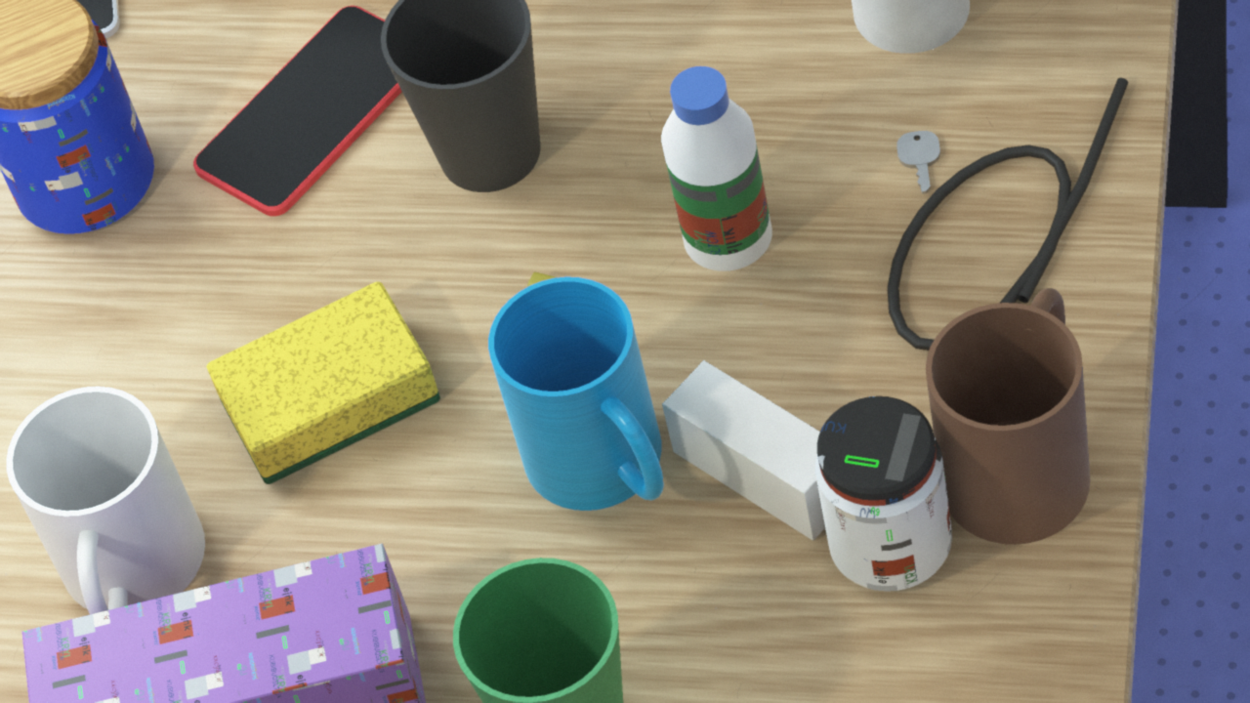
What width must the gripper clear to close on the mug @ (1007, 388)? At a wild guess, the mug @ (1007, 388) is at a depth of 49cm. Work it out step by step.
Distance ≈ 173.4 cm
Edge pixels: (934, 429), (1085, 409)
Apparent size = √((1085 - 934)² + (429 - 409)²) = 152 px
Focal length ≈ 3450 px
Physical size = distance × apparent size / focal length = 173.4 × 152 / 3450 = 7.6 cm
